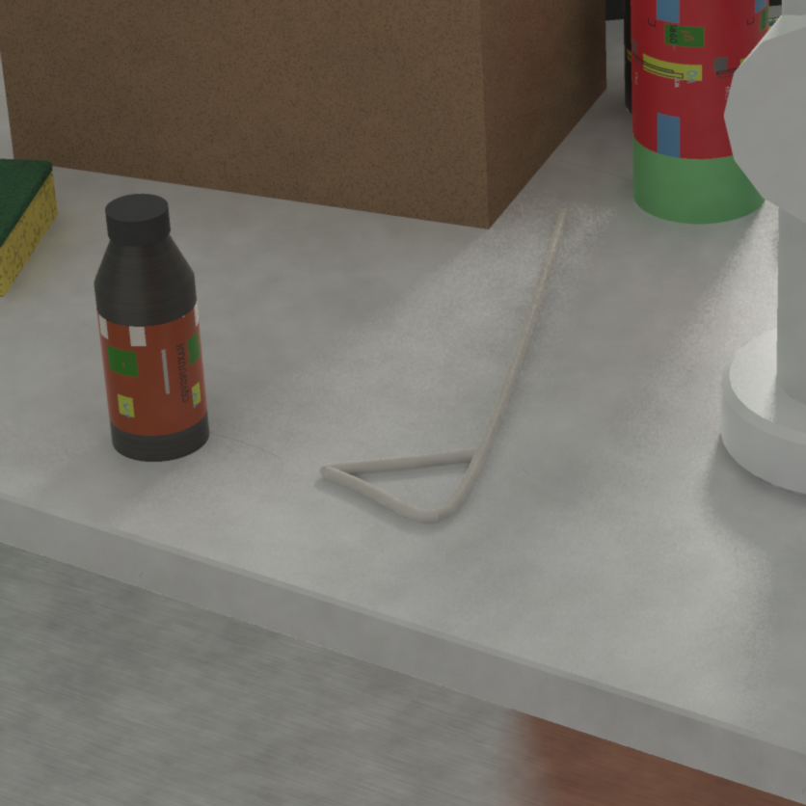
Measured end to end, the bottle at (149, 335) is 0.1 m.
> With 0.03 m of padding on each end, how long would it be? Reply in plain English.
It works out to 0.16 m.
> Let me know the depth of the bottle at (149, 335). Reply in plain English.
The range from the camera to the bottle at (149, 335) is 1.09 m.
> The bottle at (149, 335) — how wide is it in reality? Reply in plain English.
Width-wise, the bottle at (149, 335) comes in at 0.04 m.
